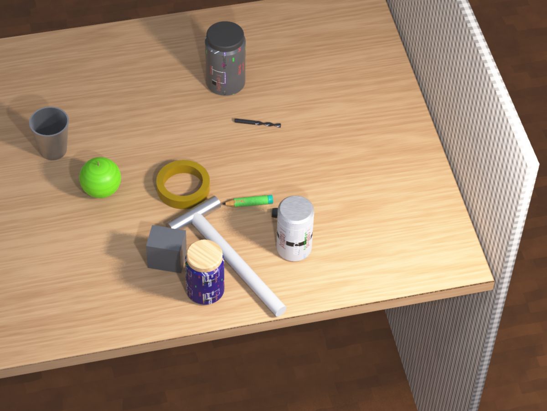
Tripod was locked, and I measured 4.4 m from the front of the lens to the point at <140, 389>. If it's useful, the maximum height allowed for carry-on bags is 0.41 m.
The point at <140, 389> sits 4.4 m from the camera.
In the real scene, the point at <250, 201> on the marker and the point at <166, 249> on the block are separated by 0.27 m, point to point.
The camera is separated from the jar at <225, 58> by 3.58 m.
